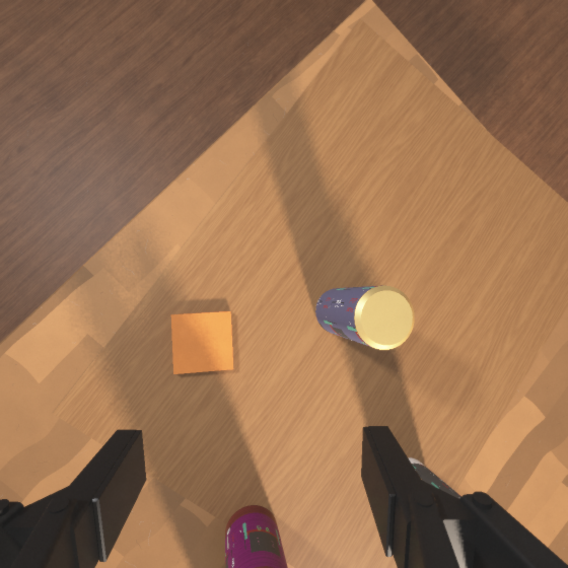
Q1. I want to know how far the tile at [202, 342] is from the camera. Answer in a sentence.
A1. Seen from the camera, the tile at [202, 342] lies at a depth of 400 mm.

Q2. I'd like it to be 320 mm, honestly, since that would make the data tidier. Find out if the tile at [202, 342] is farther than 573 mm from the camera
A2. nope

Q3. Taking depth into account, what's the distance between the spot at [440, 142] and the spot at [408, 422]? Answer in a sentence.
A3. The Euclidean distance from the spot at [440, 142] to the spot at [408, 422] measures 348 mm.

